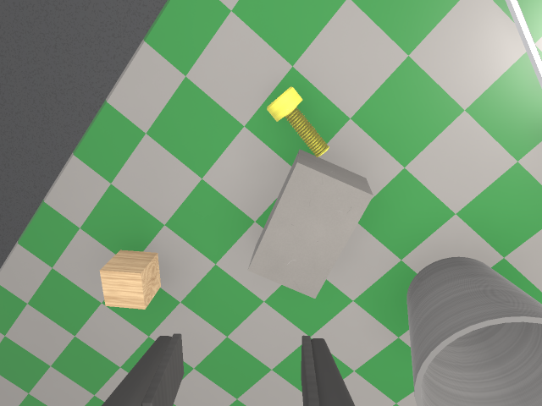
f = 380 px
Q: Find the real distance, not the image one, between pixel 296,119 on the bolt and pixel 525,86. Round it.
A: 5 inches.
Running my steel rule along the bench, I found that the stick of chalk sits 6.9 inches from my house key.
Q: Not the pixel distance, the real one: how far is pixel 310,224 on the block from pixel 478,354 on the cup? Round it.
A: 6 inches.
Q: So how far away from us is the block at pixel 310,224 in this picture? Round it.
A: 8 inches.
